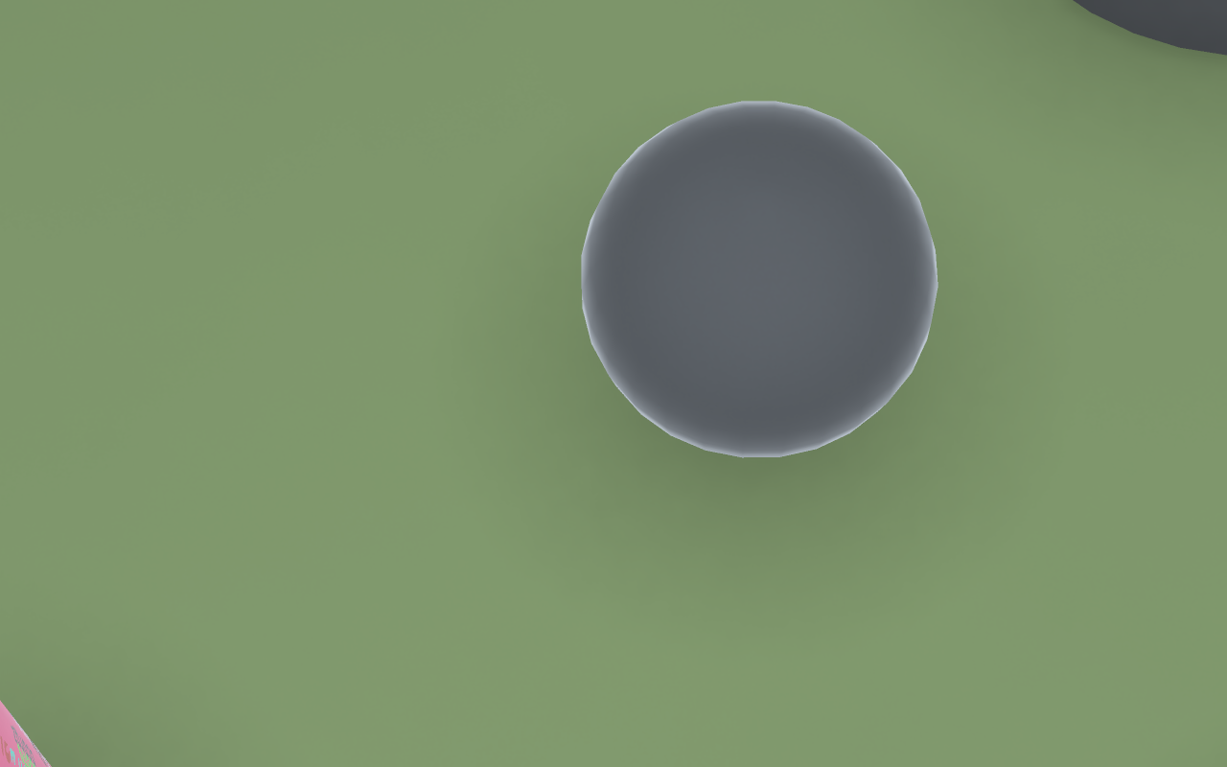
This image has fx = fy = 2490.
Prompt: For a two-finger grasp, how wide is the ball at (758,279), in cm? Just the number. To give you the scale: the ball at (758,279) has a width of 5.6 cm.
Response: 5.6

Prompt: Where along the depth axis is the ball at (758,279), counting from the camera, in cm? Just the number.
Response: 37.6

